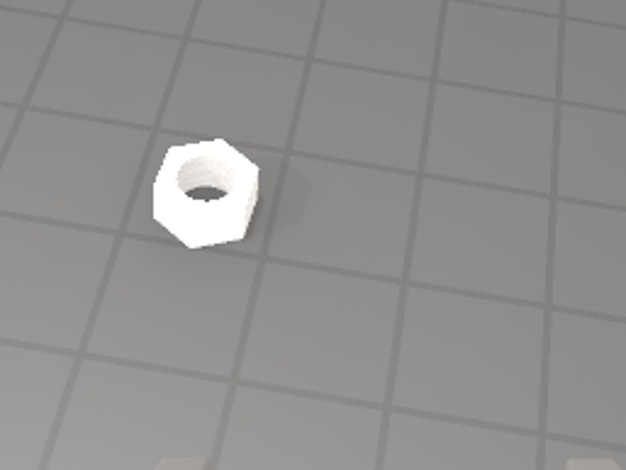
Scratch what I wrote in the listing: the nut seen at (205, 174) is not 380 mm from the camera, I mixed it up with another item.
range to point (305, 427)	246 mm
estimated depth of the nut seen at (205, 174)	276 mm
